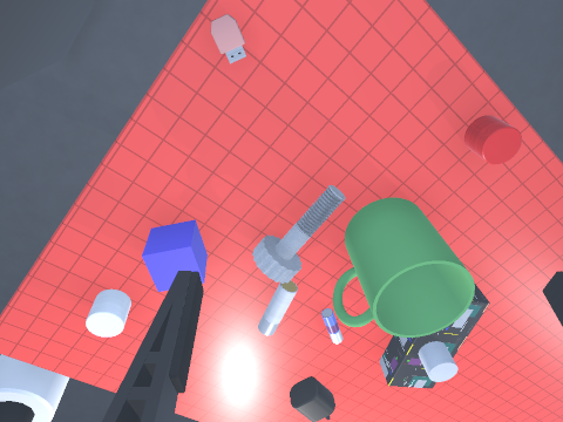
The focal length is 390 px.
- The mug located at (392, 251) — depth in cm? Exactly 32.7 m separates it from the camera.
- 32.7 m can't be right. It looks like about 32.7 cm.
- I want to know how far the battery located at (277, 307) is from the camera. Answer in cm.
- Around 42.7 cm
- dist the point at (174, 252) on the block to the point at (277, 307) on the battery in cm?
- Around 14 cm
